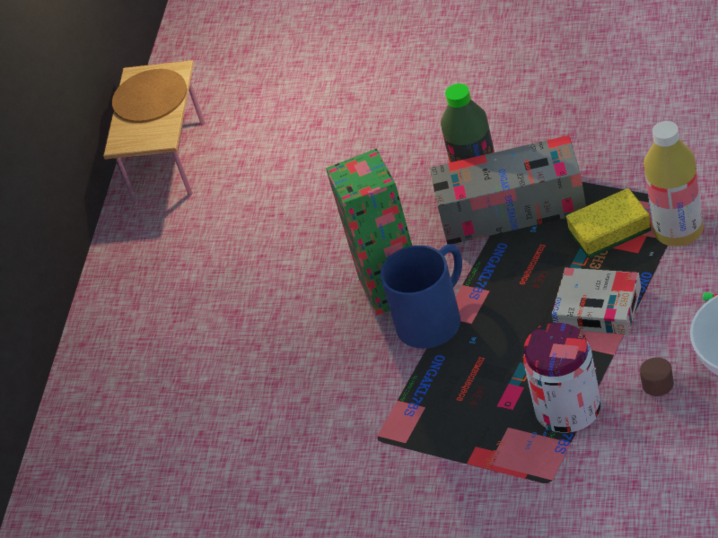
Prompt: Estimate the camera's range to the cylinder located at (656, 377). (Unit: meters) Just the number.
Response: 2.31

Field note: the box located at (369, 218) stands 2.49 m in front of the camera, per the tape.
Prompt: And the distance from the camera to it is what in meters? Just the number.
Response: 2.49

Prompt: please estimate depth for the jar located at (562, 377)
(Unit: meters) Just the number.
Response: 2.34

